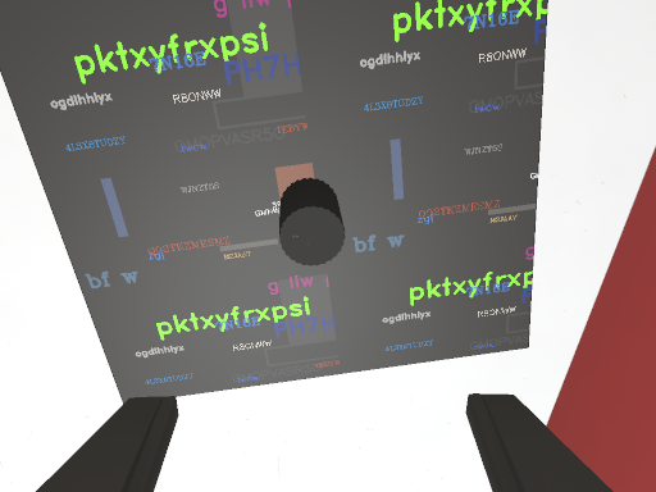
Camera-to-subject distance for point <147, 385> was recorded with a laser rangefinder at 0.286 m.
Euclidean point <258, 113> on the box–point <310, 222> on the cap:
0.052 m
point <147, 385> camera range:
0.286 m
